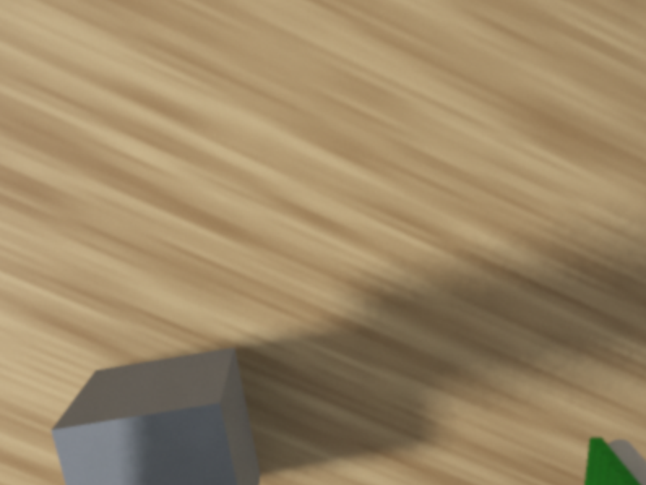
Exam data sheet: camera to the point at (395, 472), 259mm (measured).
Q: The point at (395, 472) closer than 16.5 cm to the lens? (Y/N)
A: N.
